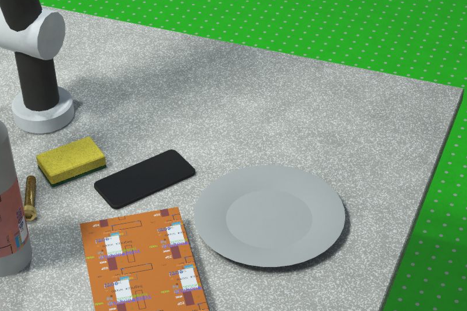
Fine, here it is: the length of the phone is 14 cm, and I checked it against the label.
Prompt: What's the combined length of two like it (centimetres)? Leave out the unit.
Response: 28

